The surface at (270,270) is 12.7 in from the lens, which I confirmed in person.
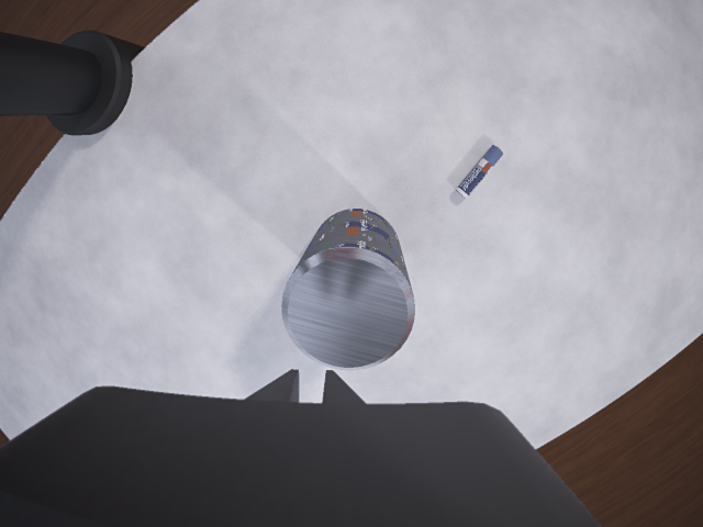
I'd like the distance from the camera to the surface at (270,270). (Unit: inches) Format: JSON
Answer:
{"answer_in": 12.7}
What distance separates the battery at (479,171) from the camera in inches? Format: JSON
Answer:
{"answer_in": 11.1}
